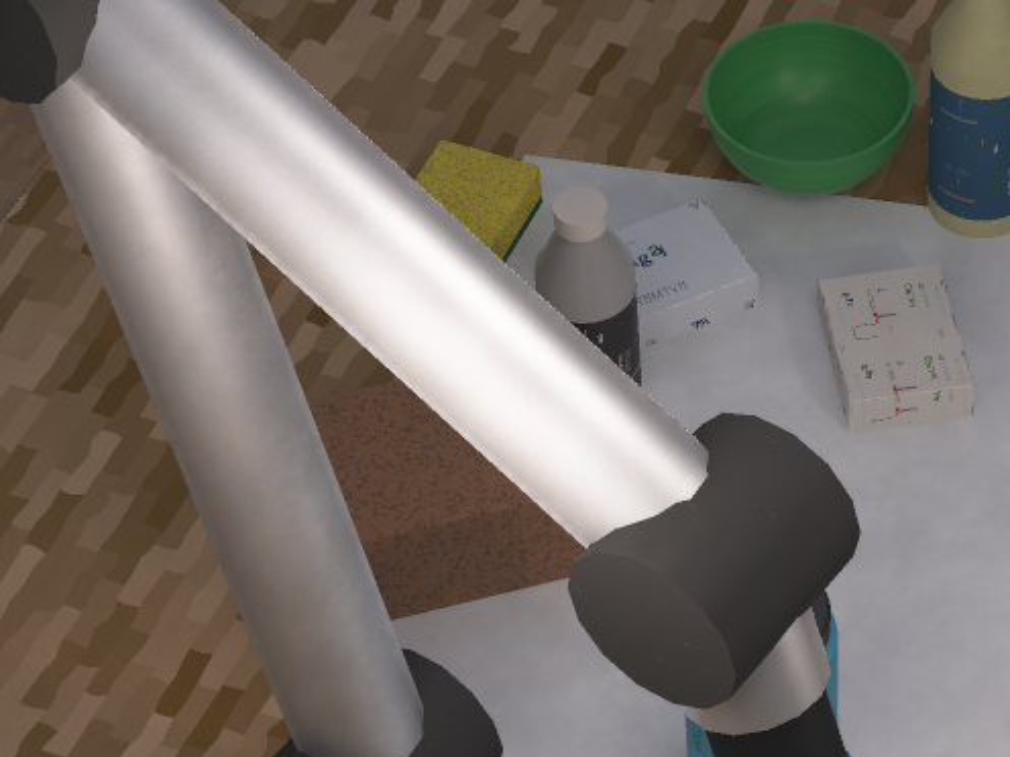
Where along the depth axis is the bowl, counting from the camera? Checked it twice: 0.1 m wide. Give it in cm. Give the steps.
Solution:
Real size ≈ 10.0 cm (from the question)
Edges: (705, 107), (911, 107)
Size in pixels = 911 − 705 = 206 px
Focal length ≈ 3950 px
Depth = focal length × real size / size in pixels = 3950 × 10.0 / 206 = 191.7 cm
